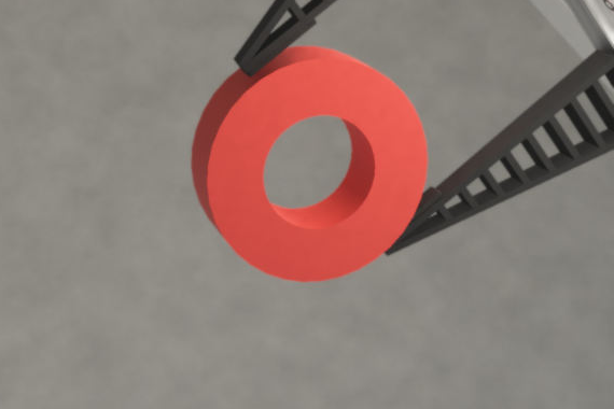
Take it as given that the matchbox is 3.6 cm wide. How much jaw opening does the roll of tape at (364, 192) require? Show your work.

Distance ~ 35.1 cm
Edges: (226, 79), (391, 244)
Size in the image = sqrt((391 - 226)**2 + (244 - 79)**2) = 233 px
Focal length ~ 1270 px
True size = distance * size in the image / focal length = 35.1 * 233 / 1270 = 6.4 cm
